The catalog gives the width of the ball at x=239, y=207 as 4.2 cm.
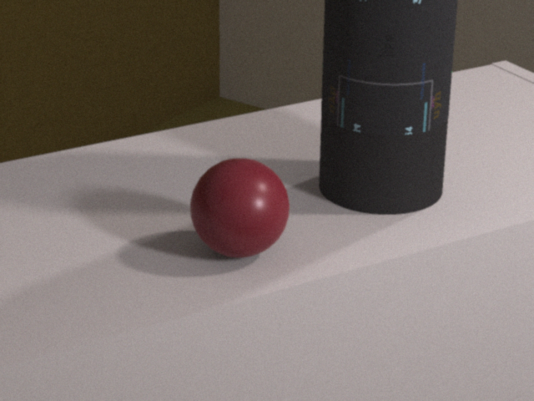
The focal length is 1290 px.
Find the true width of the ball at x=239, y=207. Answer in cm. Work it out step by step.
True size ~ 4.2 cm, as given
Answer: 4.2 cm
